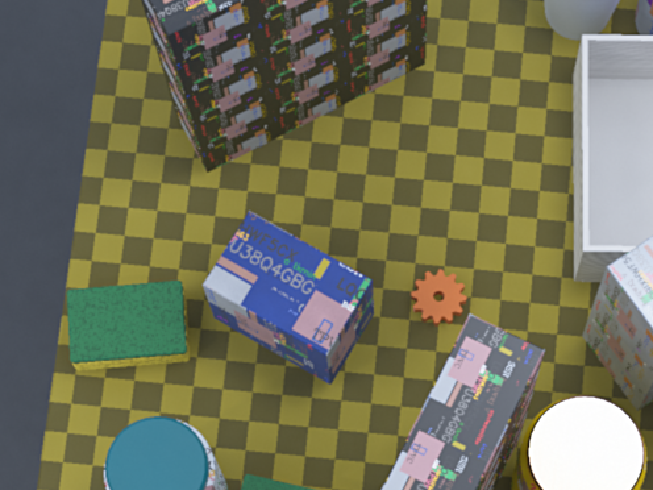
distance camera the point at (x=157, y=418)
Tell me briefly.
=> Looks like 143 centimeters.
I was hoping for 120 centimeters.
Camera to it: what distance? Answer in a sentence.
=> Its depth is about 143 centimeters.
